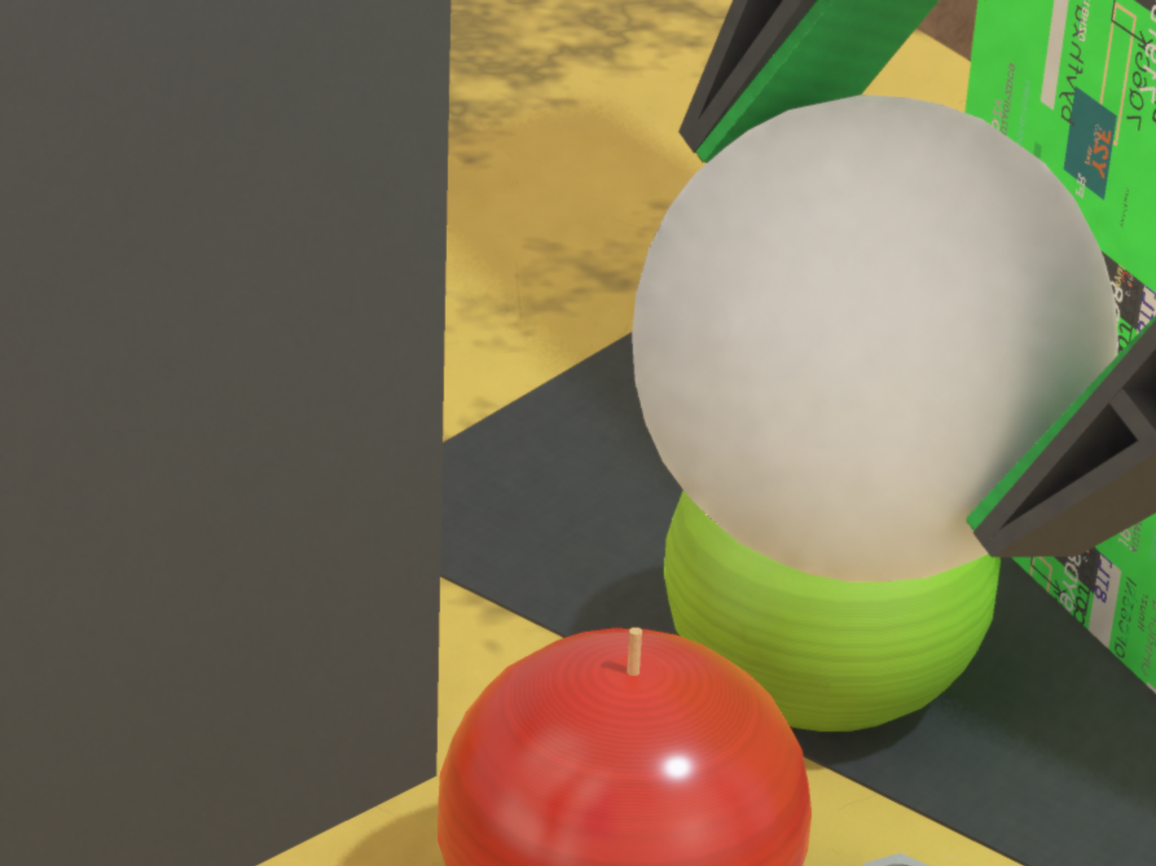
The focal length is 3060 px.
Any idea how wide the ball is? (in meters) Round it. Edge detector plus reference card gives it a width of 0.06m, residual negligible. 0.06m wide.
